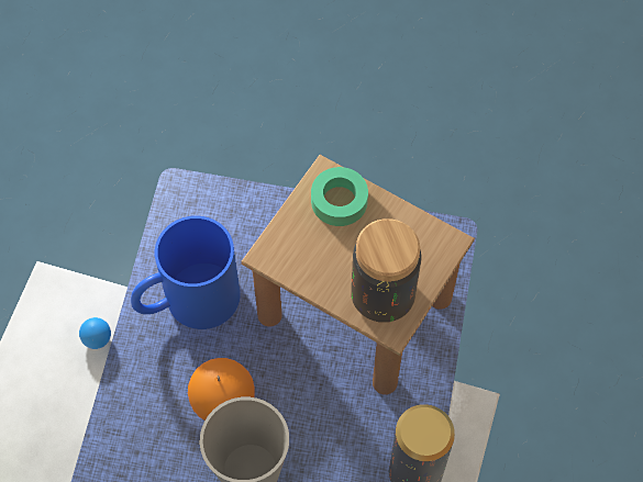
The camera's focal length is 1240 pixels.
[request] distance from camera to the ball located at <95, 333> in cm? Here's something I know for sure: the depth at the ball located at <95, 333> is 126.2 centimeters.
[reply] The camera sees the ball located at <95, 333> at a depth of 126.2 cm.
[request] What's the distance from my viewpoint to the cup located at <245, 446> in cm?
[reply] In camera coordinates, the cup located at <245, 446> has a depth of 123.6 cm.
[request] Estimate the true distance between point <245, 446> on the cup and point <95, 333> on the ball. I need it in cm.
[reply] The distance from point <245, 446> on the cup to point <95, 333> on the ball is 19.2 cm.
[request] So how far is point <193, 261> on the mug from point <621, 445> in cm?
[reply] From point <193, 261> on the mug to point <621, 445> it is 94.9 cm.
